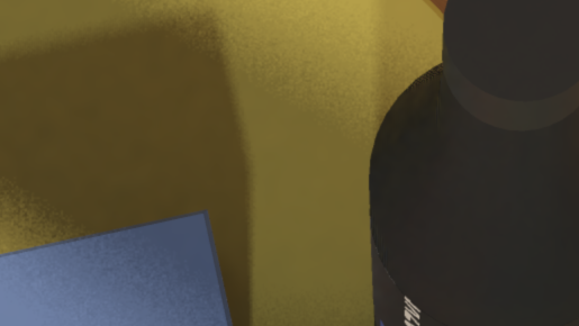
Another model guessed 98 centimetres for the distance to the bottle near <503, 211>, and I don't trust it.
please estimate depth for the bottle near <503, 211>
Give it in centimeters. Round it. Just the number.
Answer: 60
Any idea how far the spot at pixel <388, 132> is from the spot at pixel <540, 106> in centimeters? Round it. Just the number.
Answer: 9
